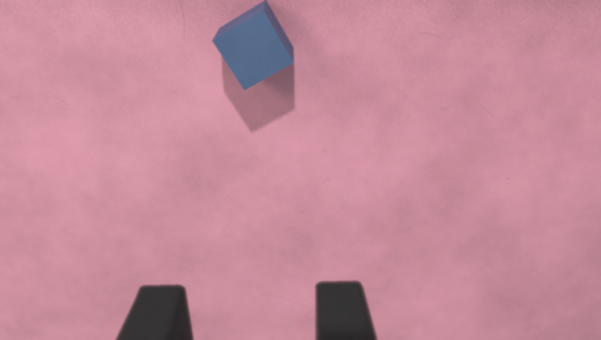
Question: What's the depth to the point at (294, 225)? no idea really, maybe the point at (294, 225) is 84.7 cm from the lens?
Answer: The distance between the lens and the point at (294, 225) is 33 cm.

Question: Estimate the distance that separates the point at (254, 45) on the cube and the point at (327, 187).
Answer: The 3D distance between the point at (254, 45) on the cube and the point at (327, 187) comes to 10.6 cm.

